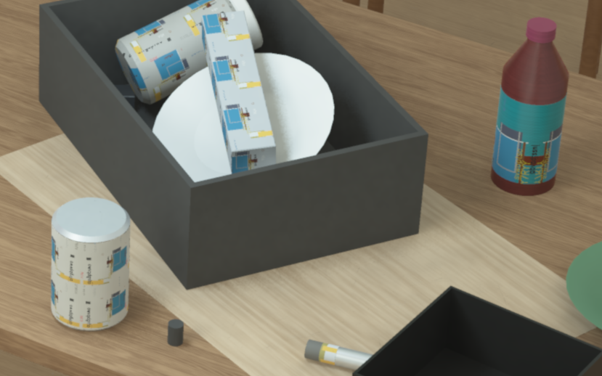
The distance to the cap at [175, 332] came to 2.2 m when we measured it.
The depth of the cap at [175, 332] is 2.2 m.
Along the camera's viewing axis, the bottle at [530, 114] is 2.38 m out.
